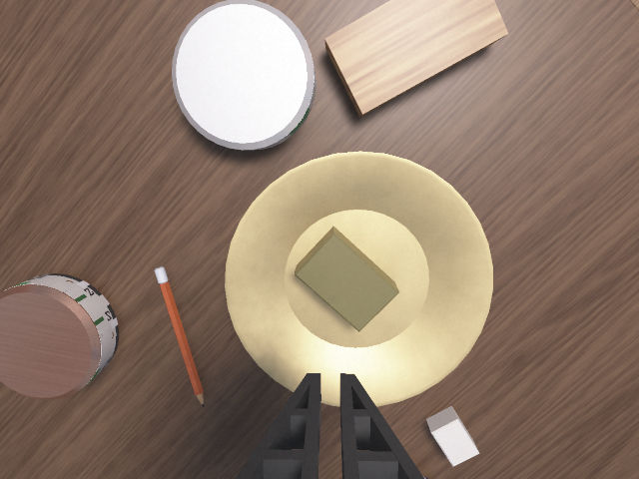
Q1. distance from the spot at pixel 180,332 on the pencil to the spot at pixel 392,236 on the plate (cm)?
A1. about 17 cm

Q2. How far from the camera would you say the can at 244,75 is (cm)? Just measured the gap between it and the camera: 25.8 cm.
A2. 25.8 cm

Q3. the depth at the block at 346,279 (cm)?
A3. about 28.8 cm

